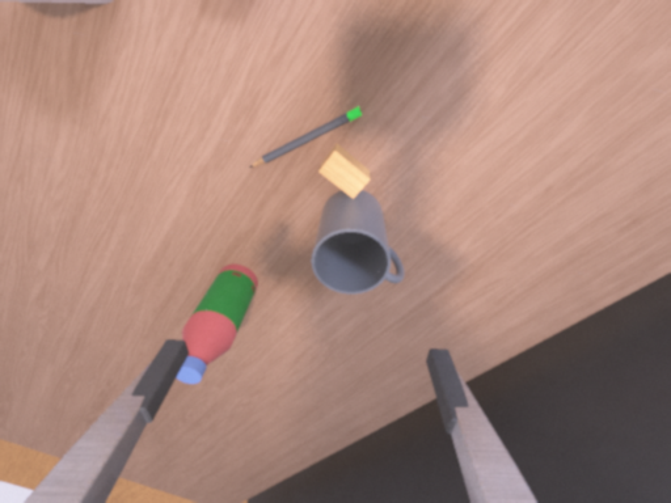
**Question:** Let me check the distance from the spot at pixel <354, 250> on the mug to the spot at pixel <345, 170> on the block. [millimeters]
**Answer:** 111 mm

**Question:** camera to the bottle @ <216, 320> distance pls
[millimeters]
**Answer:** 350 mm

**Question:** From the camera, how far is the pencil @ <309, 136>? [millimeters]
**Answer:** 328 mm

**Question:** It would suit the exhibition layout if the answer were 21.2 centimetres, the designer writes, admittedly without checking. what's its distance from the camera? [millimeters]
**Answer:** 328 mm

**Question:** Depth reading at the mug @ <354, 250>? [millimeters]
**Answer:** 388 mm

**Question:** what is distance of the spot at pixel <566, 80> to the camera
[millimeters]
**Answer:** 293 mm

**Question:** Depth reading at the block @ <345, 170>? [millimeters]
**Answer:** 320 mm

